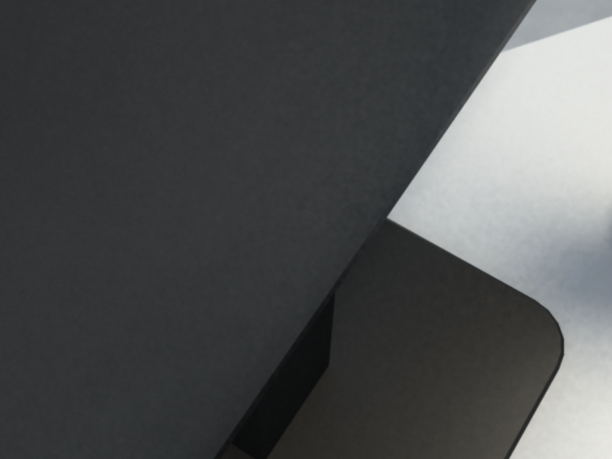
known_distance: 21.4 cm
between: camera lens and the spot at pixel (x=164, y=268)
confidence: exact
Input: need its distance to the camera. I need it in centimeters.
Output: 21.4 cm.
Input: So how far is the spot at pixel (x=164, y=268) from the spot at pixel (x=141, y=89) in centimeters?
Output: About 5.7 cm.
